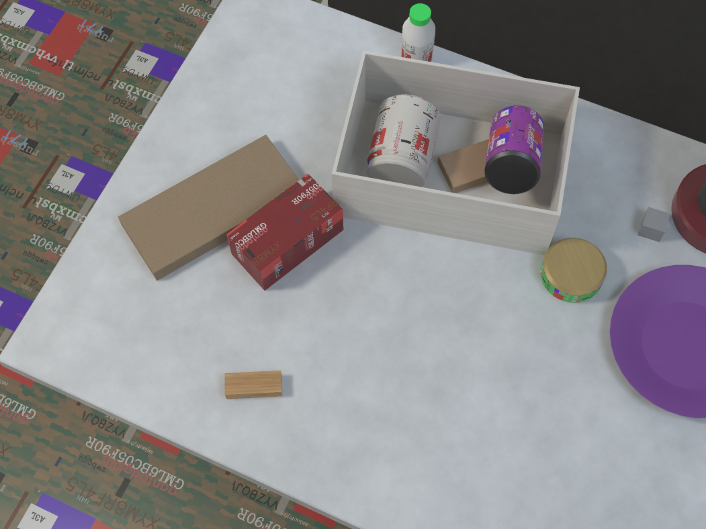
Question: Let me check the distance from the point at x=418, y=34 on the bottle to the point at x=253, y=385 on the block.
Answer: 1.8 ft

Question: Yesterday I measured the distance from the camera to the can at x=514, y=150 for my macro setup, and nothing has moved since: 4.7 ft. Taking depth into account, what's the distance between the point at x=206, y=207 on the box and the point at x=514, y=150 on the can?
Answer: 1.4 ft

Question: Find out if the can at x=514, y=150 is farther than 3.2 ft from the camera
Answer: Yes

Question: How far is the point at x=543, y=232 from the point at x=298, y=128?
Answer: 1.3 ft

